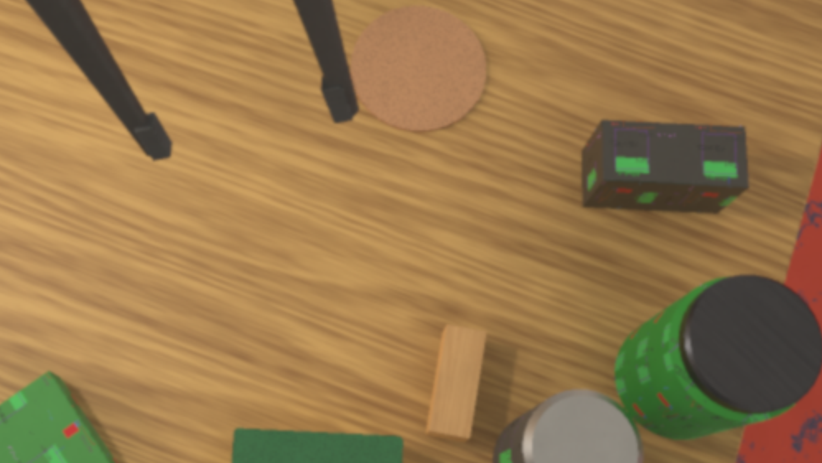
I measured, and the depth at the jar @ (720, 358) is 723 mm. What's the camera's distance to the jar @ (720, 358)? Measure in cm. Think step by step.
Distance ≈ 72.3 cm (given)
No estimate is needed, so the answer is 72.3 cm.
